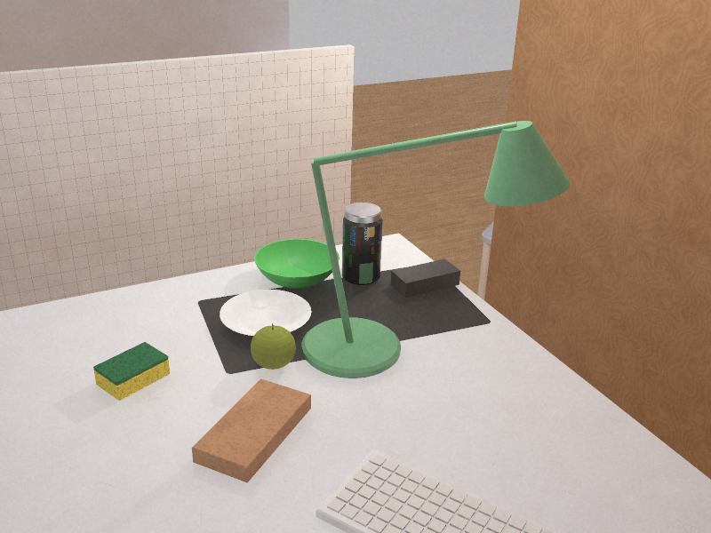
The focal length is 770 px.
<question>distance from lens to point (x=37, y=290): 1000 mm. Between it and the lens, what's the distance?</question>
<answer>1000 mm</answer>
